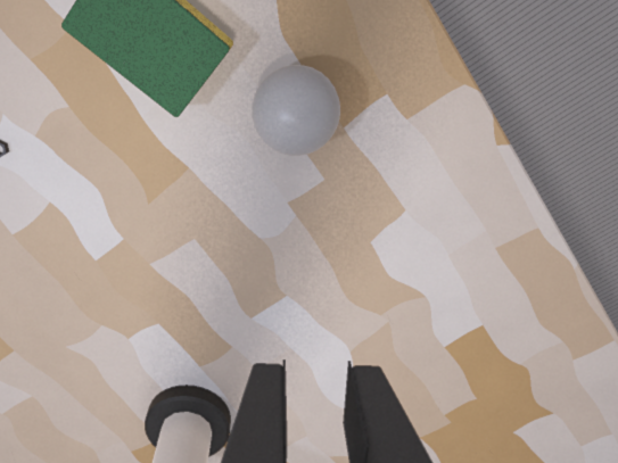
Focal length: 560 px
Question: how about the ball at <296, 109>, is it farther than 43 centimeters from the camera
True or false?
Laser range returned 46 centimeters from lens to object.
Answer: true

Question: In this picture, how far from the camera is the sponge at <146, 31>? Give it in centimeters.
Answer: 45.6

